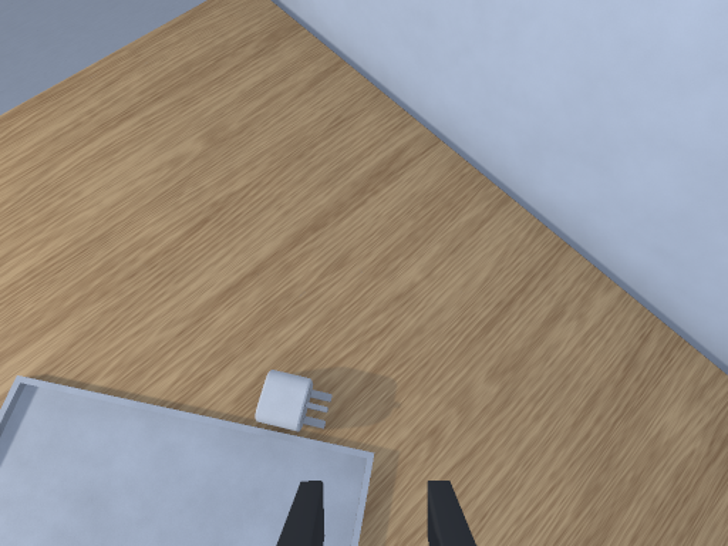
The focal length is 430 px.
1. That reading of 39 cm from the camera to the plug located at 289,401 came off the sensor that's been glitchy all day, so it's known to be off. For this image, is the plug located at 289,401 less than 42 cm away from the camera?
Yes
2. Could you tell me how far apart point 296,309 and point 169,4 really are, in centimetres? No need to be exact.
159 cm
